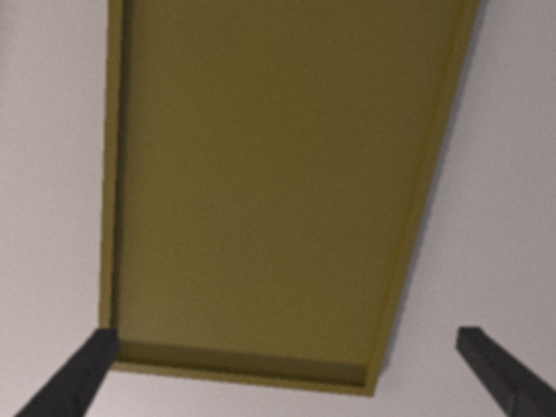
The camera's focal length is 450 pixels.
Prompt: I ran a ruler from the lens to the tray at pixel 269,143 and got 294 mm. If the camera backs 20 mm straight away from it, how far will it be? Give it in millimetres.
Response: 314 mm.

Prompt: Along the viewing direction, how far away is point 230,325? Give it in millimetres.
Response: Roughly 333 mm.

